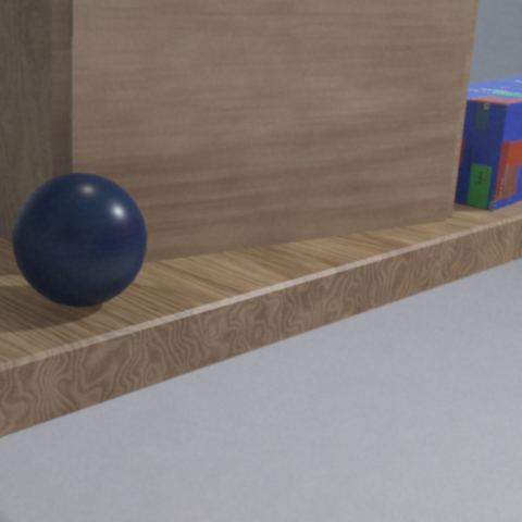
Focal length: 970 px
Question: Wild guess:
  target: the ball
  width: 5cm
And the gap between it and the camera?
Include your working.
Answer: True size ≈ 5.4 cm
Edges: (13, 240), (146, 240)
Apparent size = 146 - 13 = 133 px
Distance = focal length * true size / apparent size = 970 * 5.4 / 133 = 39.4 cm
